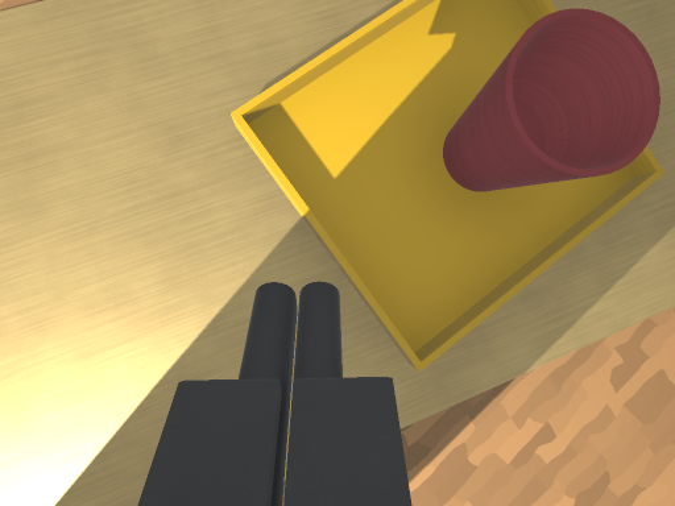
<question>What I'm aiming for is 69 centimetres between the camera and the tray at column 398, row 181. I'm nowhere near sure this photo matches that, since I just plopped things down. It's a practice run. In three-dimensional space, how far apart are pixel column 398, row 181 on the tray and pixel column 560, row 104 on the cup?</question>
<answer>9.6 centimetres</answer>
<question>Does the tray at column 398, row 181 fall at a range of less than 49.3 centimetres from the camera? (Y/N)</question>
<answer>Y</answer>
